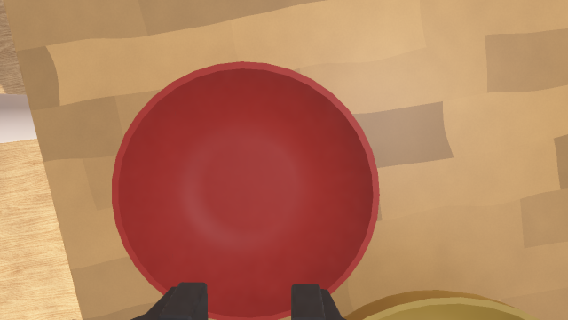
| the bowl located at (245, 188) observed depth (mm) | 205 |
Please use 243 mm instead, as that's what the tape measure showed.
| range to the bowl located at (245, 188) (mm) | 243 |
